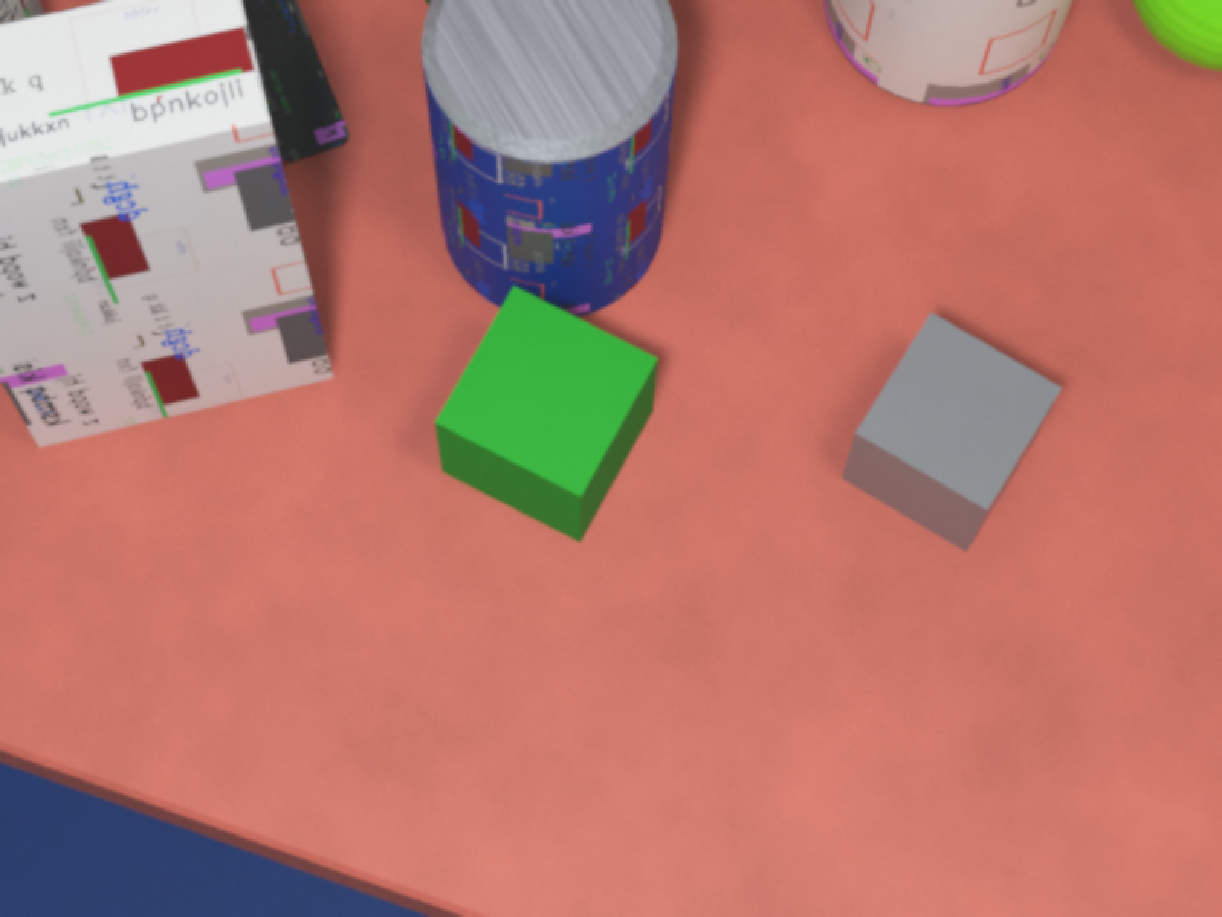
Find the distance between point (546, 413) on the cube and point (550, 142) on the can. About 8.9 cm, straight-line.
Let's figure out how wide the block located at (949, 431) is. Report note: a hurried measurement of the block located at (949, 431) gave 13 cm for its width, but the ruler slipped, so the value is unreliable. I'd put it at 4.3 cm.
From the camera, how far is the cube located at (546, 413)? I'd estimate 75.9 cm.
